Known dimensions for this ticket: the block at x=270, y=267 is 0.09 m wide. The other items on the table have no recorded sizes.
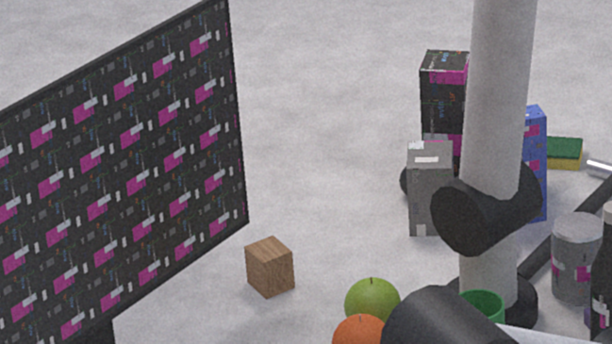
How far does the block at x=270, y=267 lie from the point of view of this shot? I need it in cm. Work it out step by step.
Real size ≈ 9.0 cm (as stated)
Edge pixels: (247, 269), (292, 264)
Size in pixels = √((292 - 247)² + (269 - 264)²) = 45 px
Focal length ≈ 1720 px
Distance from the camera = focal length × real size / size in pixels = 1720 × 9.0 / 45 = 344.0 cm
